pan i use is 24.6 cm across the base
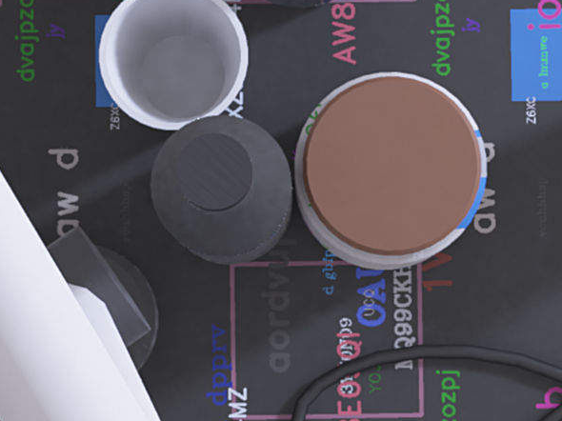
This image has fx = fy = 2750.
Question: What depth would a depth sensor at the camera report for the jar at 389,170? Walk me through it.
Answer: Physical size ~ 8.5 cm
Edge pixels: (294, 170), (486, 170)
Size in pixels = 486 - 294 = 192 px
Distance = focal length * physical size / size in pixels = 2750 * 8.5 / 192 = 121.7 cm
